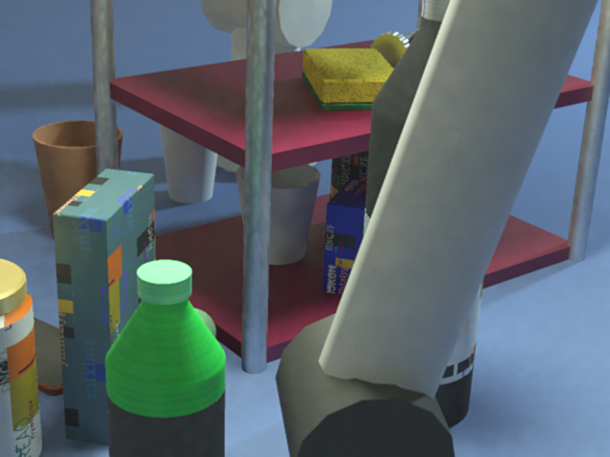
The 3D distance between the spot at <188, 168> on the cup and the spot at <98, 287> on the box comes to 46.1 centimeters.
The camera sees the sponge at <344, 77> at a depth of 91.2 centimeters.
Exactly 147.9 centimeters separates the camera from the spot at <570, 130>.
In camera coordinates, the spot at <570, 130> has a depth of 147.9 centimeters.
